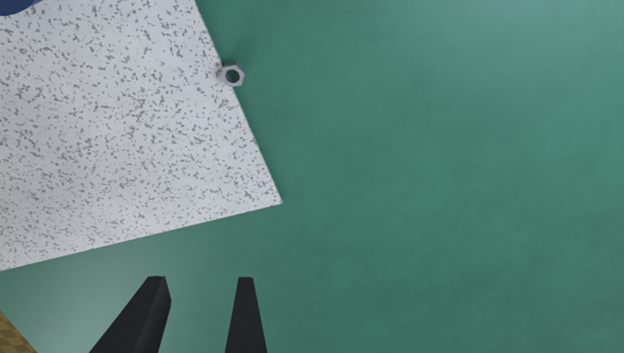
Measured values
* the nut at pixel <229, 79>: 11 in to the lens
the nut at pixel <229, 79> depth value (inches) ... 11
